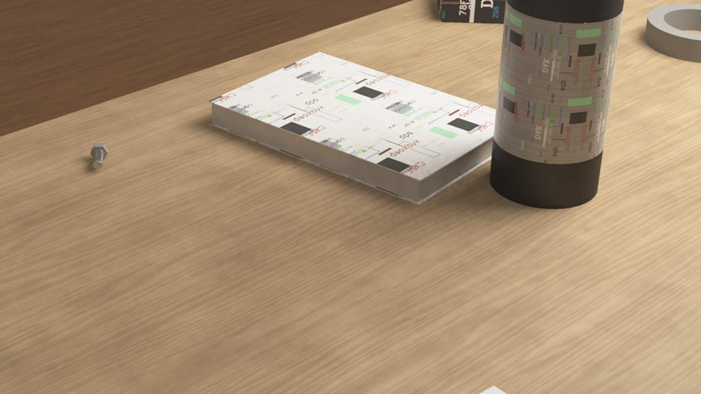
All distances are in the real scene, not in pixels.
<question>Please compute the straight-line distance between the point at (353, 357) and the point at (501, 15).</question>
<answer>~63.4 centimetres.</answer>
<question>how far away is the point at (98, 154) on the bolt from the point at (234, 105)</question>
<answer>~13.1 centimetres.</answer>
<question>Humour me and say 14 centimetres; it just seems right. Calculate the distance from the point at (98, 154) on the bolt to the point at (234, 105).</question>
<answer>~13.1 centimetres.</answer>
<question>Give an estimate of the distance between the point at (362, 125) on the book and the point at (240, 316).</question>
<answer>~27.5 centimetres.</answer>
